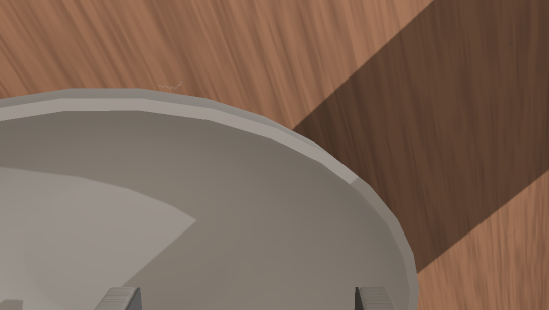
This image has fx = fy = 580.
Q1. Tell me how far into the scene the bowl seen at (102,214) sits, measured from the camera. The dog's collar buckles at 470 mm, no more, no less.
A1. 191 mm

